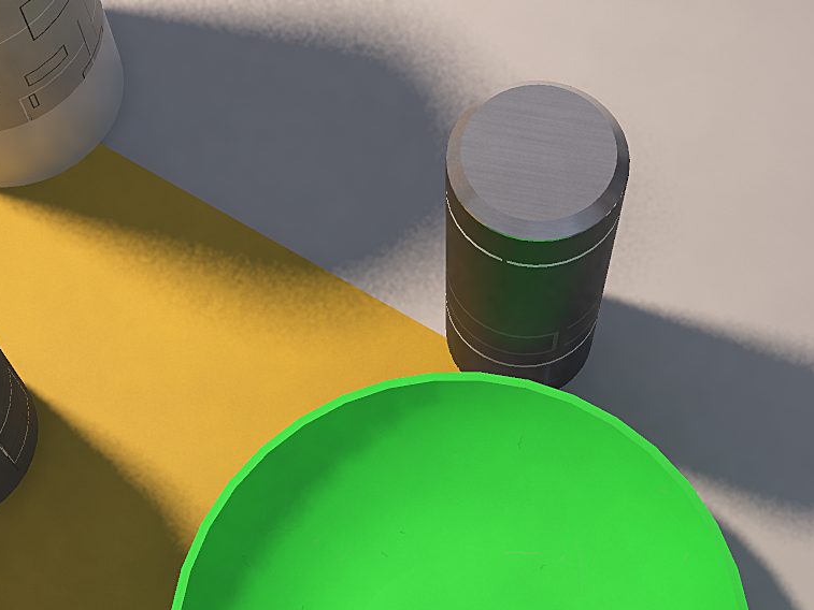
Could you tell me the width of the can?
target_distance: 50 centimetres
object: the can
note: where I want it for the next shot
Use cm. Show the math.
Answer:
Depth ≈ 46.4 cm
Endpoints: (446, 216), (613, 245)
Apparent size = √((613 − 446)² + (245 − 216)²) = 169 px
Focal length ≈ 1560 px
Real size = depth × apparent size / focal length = 46.4 × 169 / 1560 = 5.0 cm
